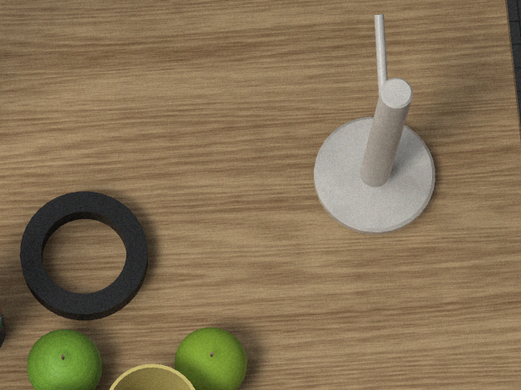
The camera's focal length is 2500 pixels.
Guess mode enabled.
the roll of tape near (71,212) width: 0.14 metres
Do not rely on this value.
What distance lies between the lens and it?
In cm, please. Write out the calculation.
Physical span: about 11.3 cm
Opposite edges: (20, 255), (147, 255)
Span in pixels = 147 - 20 = 127 px
Distance = focal length * physical span / span in pixels = 2500 * 11.3 / 127 = 222.4 cm
